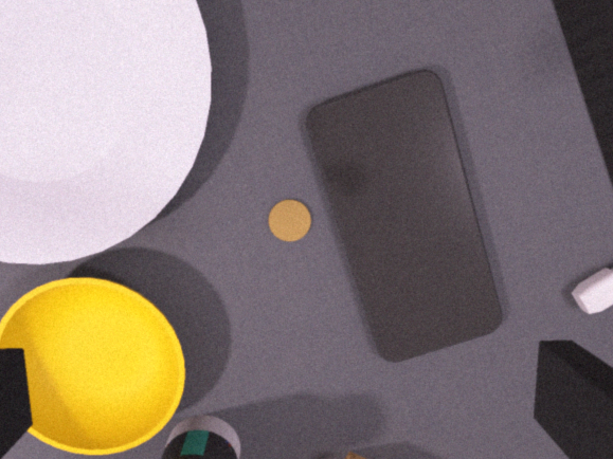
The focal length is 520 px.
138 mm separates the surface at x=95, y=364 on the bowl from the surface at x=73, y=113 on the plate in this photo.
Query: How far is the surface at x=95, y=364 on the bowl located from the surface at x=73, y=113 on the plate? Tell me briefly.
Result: 138 mm
